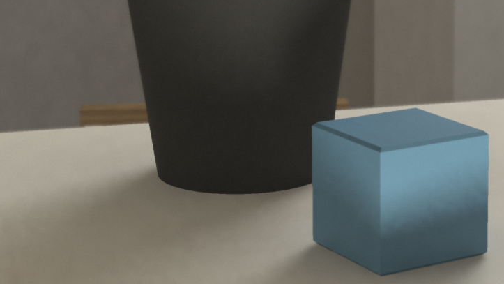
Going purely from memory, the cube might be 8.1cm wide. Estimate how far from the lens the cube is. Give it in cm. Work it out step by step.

Real size ≈ 5.7 cm
Endpoints: (312, 191), (487, 191)
Size in the image = 487 − 312 = 175 px
Focal length ≈ 1600 px
Distance = focal length × real size ÷ size in the image = 1600 × 5.7 ÷ 175 = 52.1 cm
